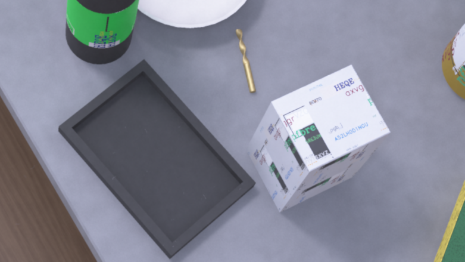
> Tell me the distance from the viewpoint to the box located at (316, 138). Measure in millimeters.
986 mm
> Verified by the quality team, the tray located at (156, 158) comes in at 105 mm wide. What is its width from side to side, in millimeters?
105 mm
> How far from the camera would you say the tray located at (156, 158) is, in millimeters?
1154 mm
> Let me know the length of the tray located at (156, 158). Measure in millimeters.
155 mm
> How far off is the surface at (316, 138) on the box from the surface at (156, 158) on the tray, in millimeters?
180 mm
